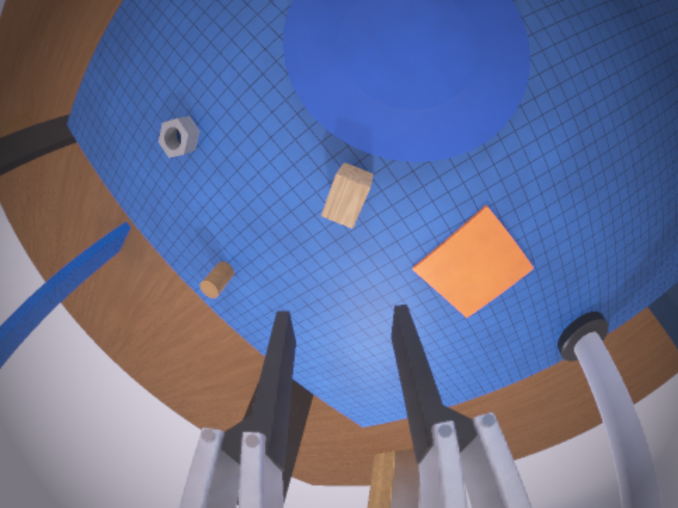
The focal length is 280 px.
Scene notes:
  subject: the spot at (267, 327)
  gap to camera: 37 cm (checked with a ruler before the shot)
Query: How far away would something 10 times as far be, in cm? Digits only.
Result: 370
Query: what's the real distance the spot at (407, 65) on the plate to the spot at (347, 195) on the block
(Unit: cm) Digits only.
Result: 12
